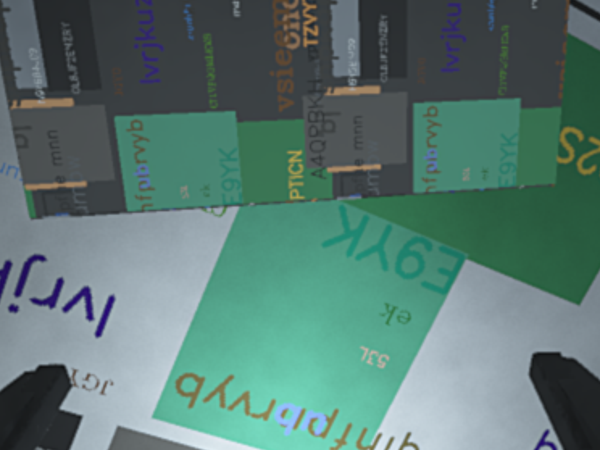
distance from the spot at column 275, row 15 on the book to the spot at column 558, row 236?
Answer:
15.7 cm
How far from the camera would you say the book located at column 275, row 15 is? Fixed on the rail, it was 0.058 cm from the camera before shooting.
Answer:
0.058 cm can't be right. It looks like about 17.8 cm.
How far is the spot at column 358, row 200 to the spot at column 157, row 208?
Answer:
8.3 cm
